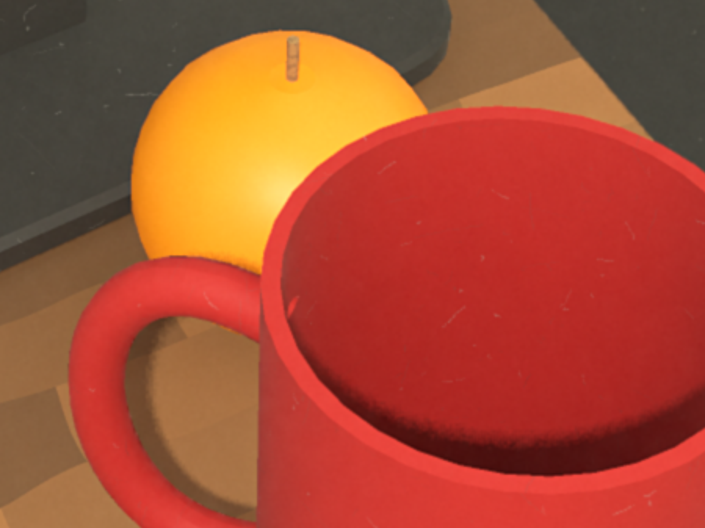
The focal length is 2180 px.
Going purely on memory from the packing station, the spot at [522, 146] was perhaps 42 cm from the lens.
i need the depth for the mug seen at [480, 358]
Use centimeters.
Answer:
39.7 cm.
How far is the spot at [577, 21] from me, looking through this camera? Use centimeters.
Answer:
197.9 cm.
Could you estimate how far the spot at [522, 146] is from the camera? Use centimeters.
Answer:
35.8 cm.
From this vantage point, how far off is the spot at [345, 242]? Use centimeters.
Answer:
35.9 cm.
